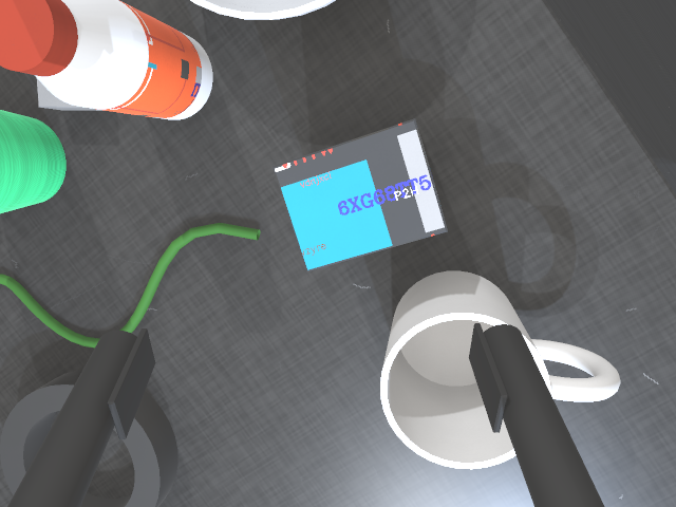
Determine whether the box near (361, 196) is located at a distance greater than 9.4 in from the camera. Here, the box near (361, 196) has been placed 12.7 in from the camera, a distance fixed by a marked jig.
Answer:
yes
